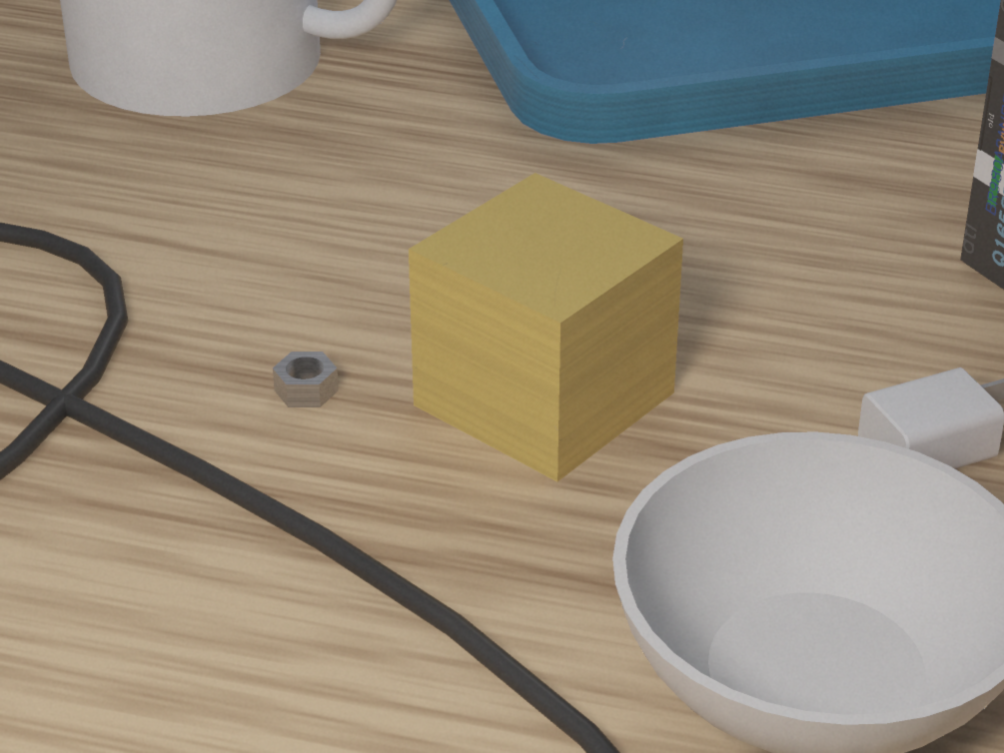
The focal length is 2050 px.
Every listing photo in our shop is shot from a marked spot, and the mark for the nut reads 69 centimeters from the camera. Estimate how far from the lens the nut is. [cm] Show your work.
Distance = 69.0 cm (given)
No estimate is needed, so the answer is 69.0 cm.
